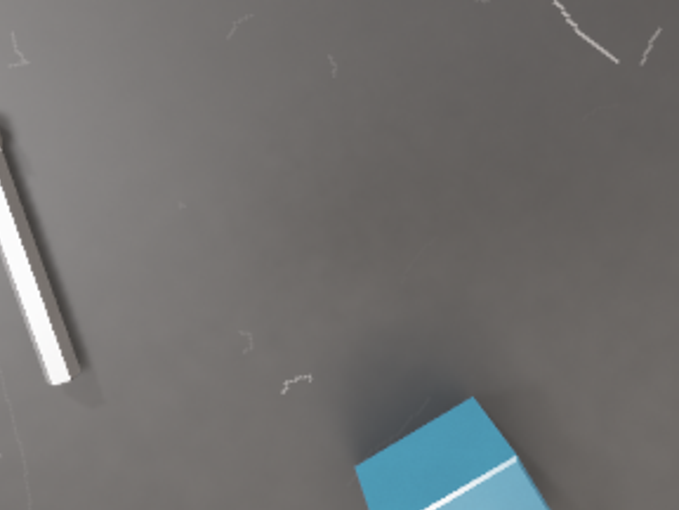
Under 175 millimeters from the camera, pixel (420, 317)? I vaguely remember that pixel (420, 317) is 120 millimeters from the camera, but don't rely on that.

nope

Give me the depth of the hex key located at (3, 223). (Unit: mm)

220 millimeters

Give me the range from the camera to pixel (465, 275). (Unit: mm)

244 millimeters

